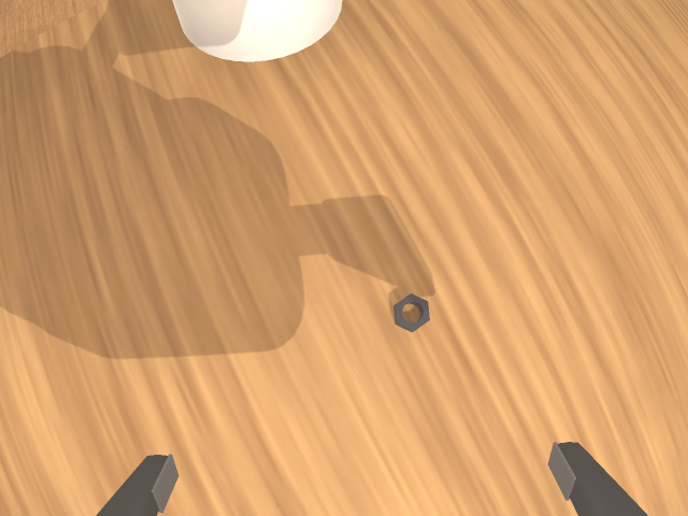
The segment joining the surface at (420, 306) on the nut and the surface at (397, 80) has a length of 11 cm.
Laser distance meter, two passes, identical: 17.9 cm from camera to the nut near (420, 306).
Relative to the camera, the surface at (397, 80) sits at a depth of 21.1 cm.
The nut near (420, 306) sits 17.9 cm from the camera.
